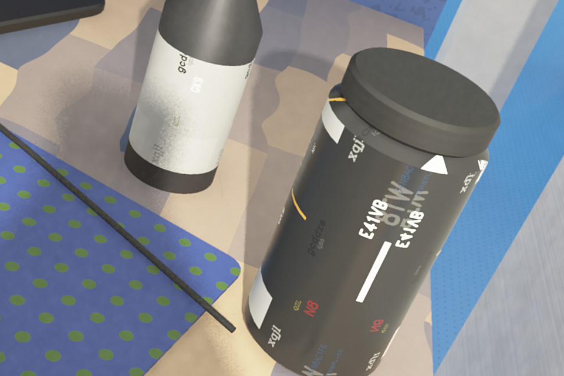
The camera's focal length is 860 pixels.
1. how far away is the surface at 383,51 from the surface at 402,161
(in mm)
Somewhere around 64 mm.
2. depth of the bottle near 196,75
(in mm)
Depth: 476 mm.
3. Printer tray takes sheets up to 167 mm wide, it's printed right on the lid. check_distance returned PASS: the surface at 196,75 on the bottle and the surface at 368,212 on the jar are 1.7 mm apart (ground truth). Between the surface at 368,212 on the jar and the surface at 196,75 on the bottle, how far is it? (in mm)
I think there's been a mix-up: it looks like 157 mm, not 1.7 mm.
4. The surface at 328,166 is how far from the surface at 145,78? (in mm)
~172 mm
